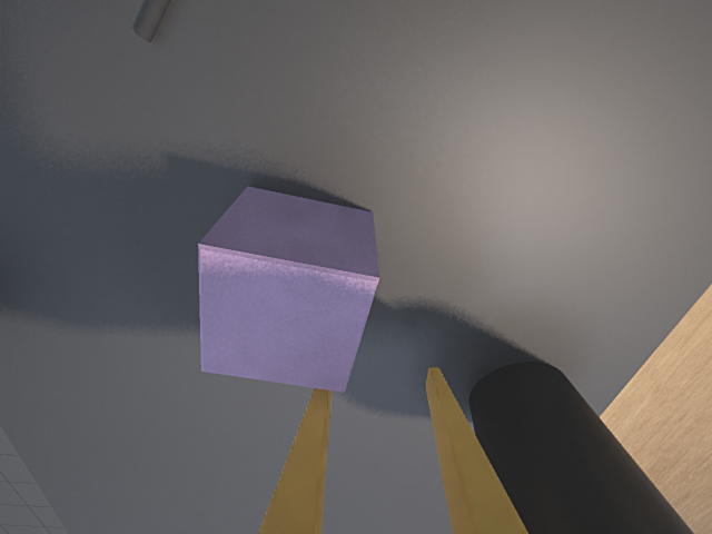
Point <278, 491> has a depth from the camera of 84 mm.
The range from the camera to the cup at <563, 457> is 119 mm.
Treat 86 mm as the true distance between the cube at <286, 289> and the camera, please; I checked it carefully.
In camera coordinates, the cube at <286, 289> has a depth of 86 mm.
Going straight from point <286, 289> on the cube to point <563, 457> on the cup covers 113 mm.
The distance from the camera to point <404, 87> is 101 mm.
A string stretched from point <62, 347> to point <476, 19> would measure 208 mm.
